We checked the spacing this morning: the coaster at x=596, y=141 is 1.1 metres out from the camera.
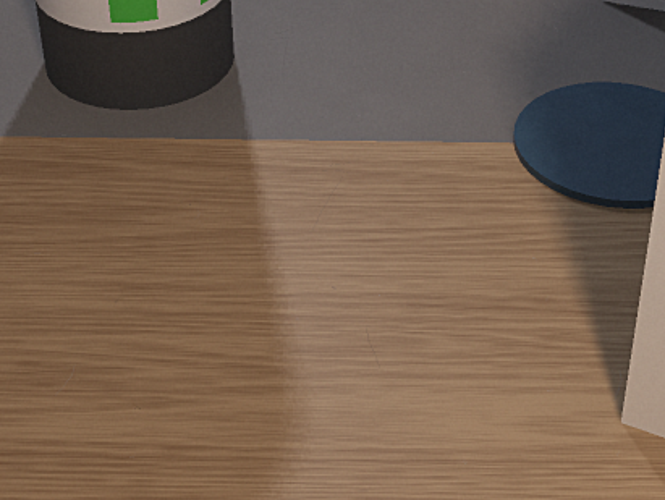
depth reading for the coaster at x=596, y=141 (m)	1.1
